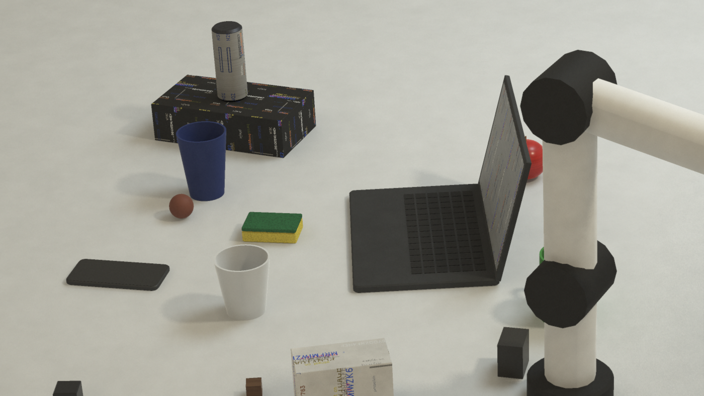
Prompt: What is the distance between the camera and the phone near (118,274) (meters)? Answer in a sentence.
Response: The depth of the phone near (118,274) is 2.7 meters.

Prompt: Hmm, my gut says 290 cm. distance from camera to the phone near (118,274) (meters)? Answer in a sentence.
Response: The phone near (118,274) has a depth from the camera of 2.7 meters.

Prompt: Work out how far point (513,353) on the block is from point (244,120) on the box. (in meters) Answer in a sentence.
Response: Measured point to point, point (513,353) on the block and point (244,120) on the box are 0.85 meters apart.

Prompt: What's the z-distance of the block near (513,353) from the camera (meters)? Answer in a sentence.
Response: In camera coordinates, the block near (513,353) has a depth of 2.39 meters.

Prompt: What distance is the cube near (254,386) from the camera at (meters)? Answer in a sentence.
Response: The distance between the lens and the cube near (254,386) is 2.39 meters.

